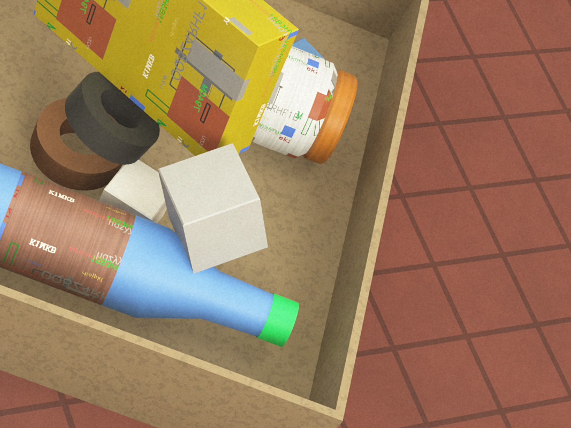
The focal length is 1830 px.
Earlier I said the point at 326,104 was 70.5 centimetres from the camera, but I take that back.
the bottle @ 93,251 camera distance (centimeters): 111.1
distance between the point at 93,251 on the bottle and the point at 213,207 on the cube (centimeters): 7.9
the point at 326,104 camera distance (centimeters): 123.5
